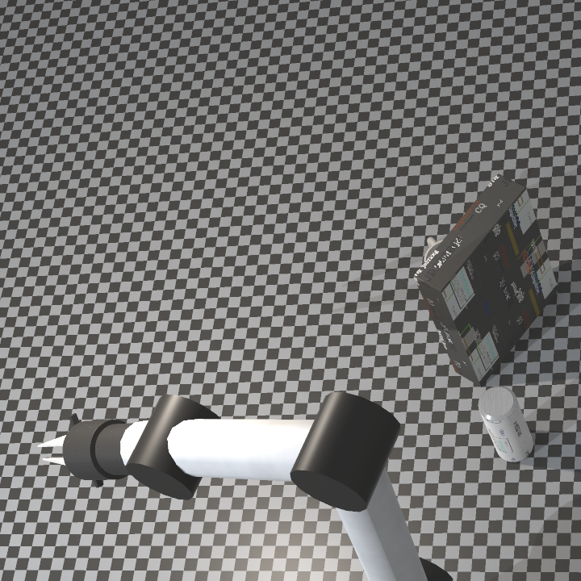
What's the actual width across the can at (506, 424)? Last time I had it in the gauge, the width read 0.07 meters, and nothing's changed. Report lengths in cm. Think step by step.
Real span ≈ 7.0 cm (from the question)
Answer: 7.0 cm
